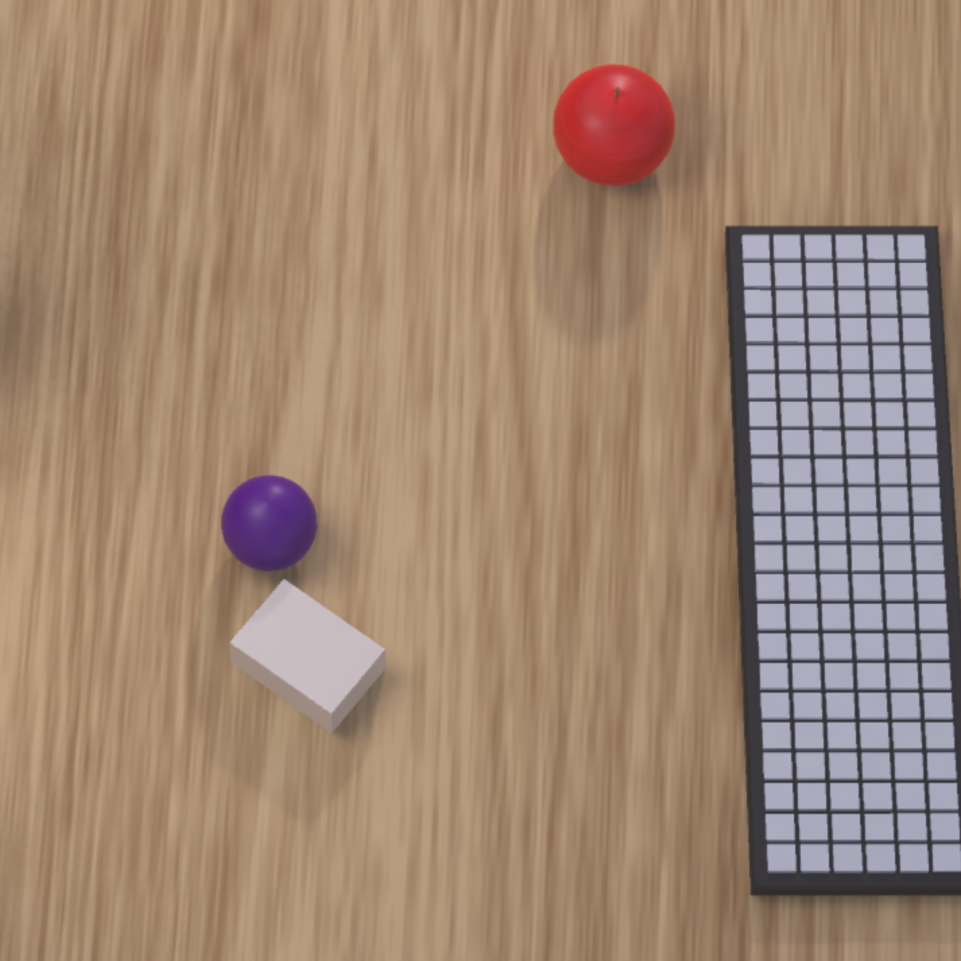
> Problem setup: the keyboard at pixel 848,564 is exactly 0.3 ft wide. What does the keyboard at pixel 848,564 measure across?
0.3 ft
